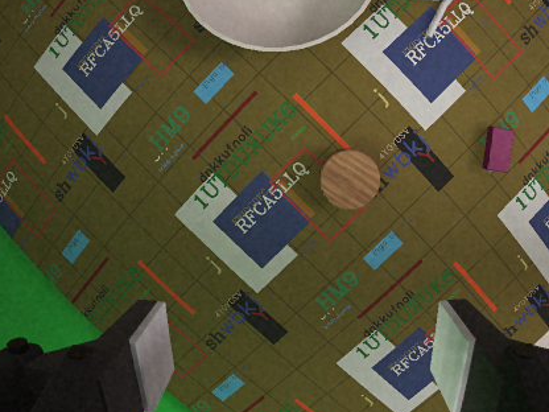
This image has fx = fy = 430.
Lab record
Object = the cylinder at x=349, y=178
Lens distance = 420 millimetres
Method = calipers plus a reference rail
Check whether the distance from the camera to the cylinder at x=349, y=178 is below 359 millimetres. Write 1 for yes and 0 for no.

0

